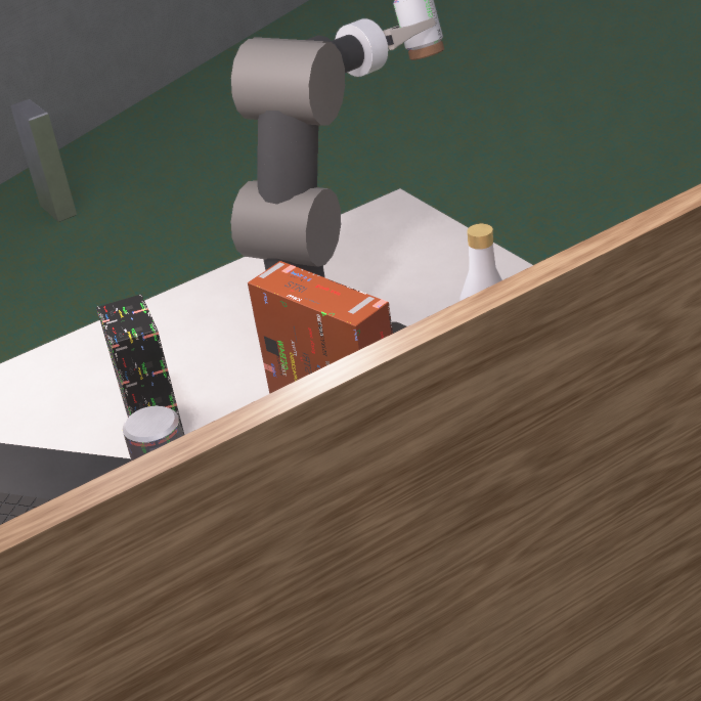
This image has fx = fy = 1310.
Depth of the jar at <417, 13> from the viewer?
2.025 meters

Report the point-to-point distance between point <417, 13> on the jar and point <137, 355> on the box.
0.778 meters

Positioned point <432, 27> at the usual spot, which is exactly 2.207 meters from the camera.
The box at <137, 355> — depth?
1.703 meters

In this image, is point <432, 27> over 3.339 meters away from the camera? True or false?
false

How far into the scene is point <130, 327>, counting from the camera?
1.705 meters

